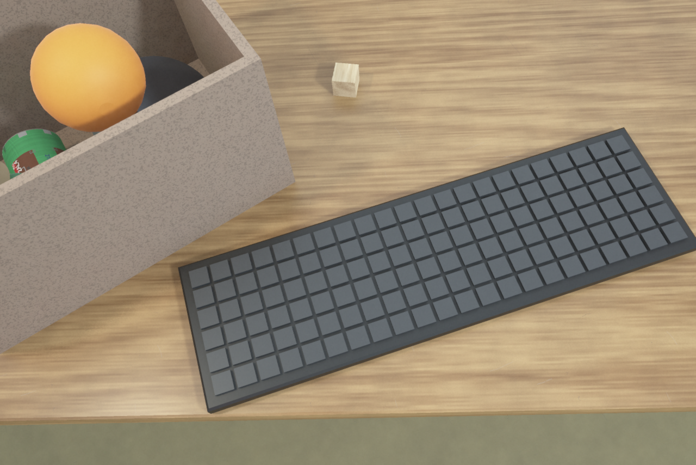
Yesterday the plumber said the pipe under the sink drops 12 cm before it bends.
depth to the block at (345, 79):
57.1 cm
